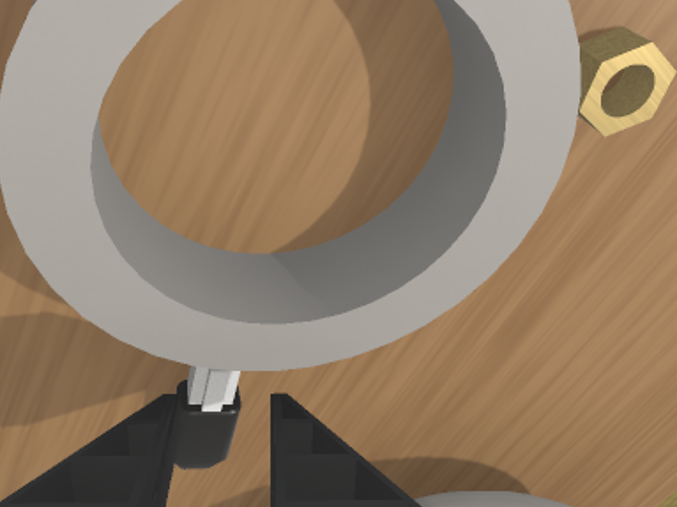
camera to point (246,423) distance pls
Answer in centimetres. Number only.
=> 19.4
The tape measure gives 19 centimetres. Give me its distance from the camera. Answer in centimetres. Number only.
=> 19
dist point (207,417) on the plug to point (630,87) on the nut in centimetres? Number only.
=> 12.8
